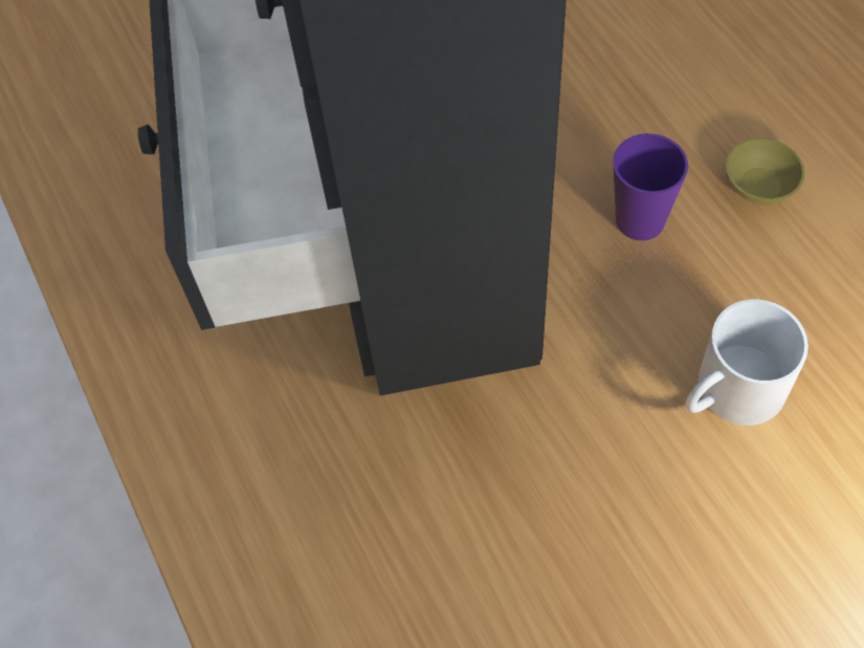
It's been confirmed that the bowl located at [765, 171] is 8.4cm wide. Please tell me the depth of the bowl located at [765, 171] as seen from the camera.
130.9cm

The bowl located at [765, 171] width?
8.4cm

